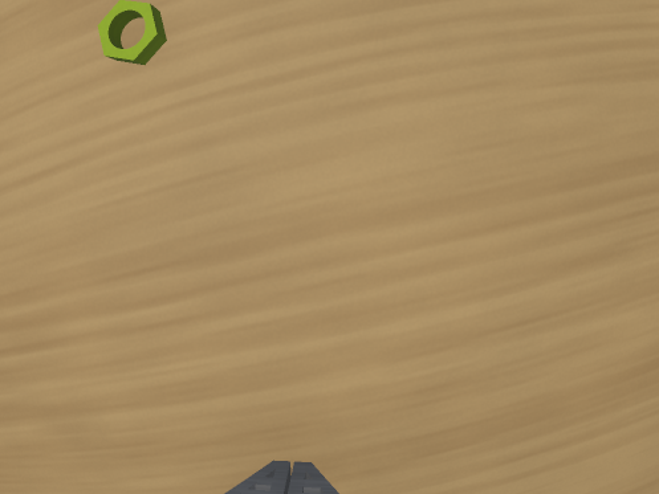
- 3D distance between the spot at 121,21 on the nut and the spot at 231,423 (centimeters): 10
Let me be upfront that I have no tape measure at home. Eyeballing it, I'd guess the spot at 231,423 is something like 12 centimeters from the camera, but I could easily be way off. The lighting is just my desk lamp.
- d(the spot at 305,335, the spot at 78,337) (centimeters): 6
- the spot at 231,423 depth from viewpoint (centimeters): 11
